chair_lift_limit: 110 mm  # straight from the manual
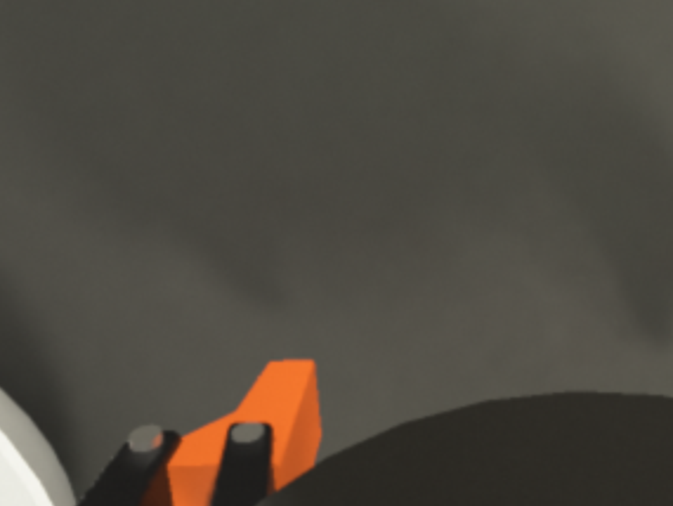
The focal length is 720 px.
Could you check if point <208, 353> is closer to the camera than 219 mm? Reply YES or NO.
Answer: YES
